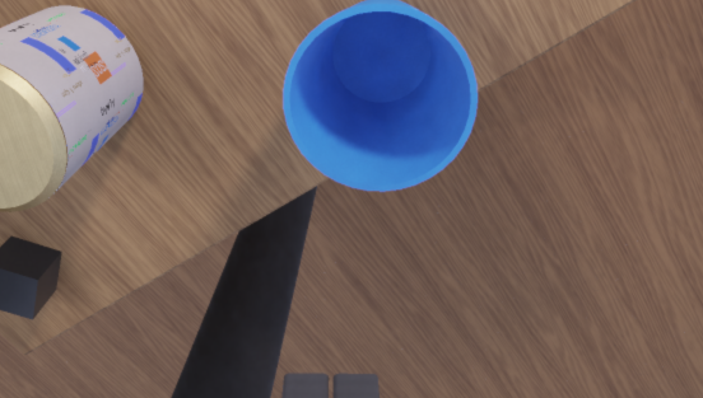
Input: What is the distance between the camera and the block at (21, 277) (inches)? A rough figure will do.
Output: About 16 inches.
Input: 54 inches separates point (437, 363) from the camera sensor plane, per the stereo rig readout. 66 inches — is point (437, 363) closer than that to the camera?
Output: yes
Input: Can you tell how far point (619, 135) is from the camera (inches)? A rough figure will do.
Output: The depth is 44 inches.
